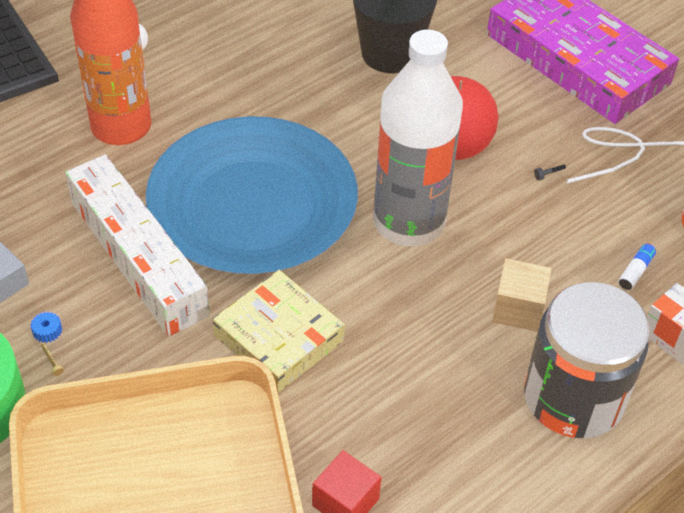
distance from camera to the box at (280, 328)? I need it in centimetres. 102.4 cm.
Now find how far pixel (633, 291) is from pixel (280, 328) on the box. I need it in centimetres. 32.2 cm.
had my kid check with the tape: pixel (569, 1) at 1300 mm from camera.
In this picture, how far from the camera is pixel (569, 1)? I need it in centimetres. 130 cm.
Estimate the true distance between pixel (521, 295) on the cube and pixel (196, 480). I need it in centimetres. 31.5 cm.
